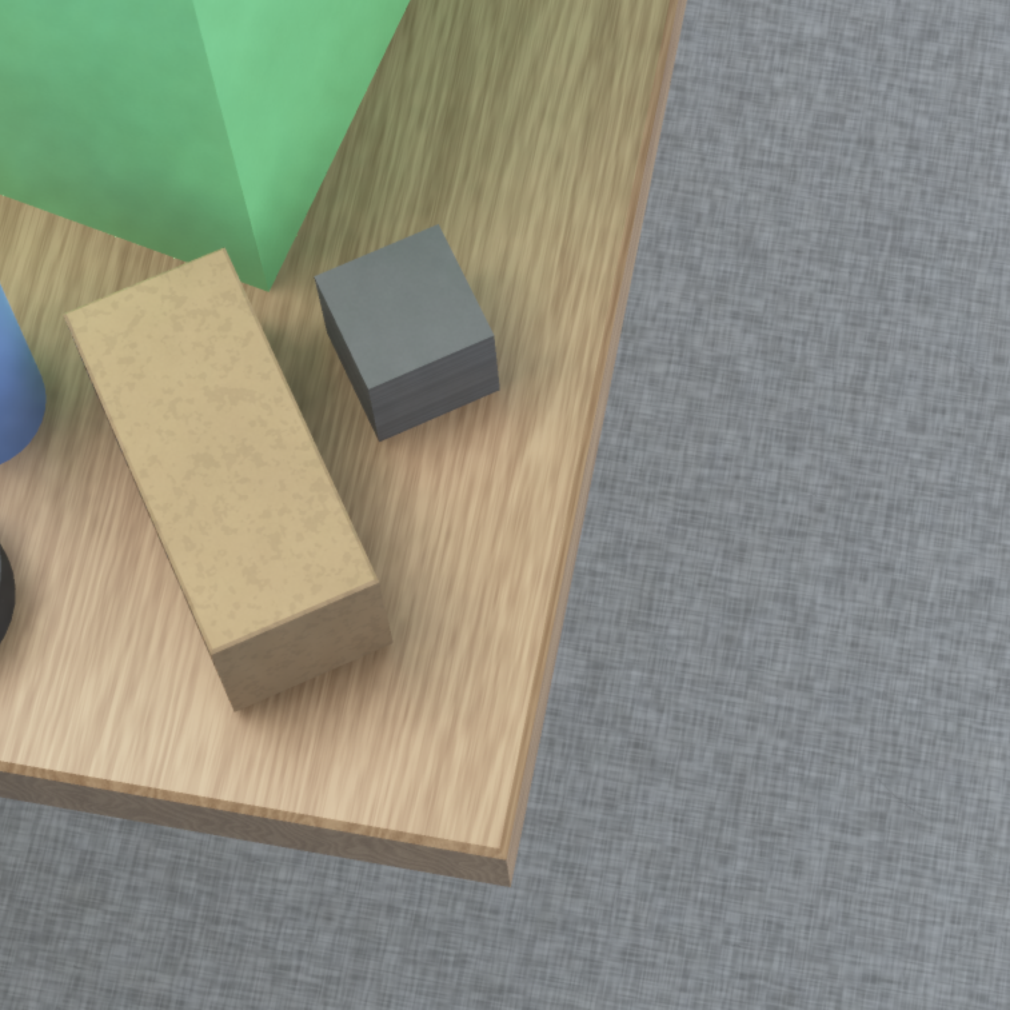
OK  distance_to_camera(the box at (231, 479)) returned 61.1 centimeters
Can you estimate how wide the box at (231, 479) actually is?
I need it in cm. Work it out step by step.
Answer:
Depth: about 61.1 cm (as stated)
Edges: (149, 512), (313, 441)
Size in pixels = sqrt((313 - 149)^2 + (512 - 441)^2) = 179 px
Focal length: about 3100 px
True size = depth * size in pixels / focal length = 61.1 * 179 / 3100 = 3.5 cm
